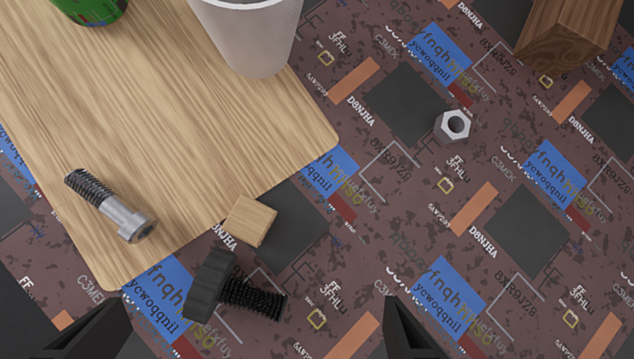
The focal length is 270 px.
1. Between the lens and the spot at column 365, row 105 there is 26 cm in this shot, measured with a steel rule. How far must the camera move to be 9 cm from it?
17 cm.
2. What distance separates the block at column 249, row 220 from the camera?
About 20 cm.
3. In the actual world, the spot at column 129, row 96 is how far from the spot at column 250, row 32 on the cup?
About 13 cm.
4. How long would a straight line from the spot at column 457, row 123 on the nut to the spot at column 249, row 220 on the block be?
About 21 cm.
